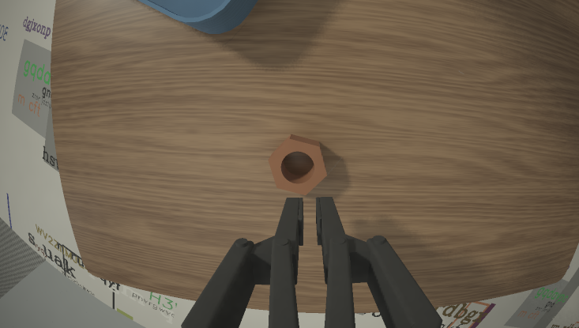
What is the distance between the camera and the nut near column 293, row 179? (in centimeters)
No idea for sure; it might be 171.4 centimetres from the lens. 17.9 centimetres
